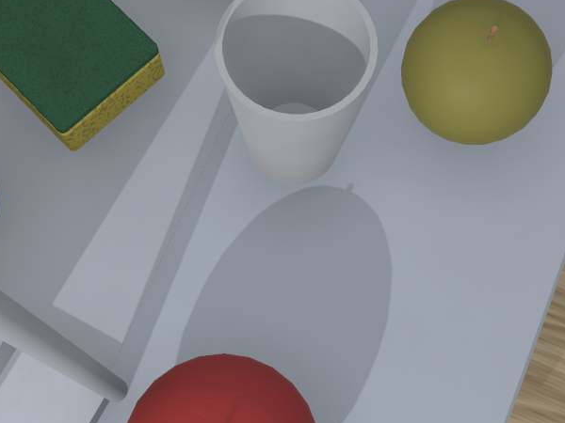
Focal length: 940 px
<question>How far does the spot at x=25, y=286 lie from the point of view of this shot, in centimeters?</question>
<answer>The spot at x=25, y=286 sits about 45.4 centimetres away.</answer>
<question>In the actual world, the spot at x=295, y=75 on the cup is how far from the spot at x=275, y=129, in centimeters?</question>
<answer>They're about 8.1 centimetres apart.</answer>
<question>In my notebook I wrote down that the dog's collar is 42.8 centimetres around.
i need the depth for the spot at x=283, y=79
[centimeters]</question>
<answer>Its depth is about 45.5 centimetres.</answer>
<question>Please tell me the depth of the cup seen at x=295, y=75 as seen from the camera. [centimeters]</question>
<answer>The cup seen at x=295, y=75 sits about 45.3 centimetres away.</answer>
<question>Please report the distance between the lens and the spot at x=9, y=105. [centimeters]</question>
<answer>That's 48.2 centimetres.</answer>
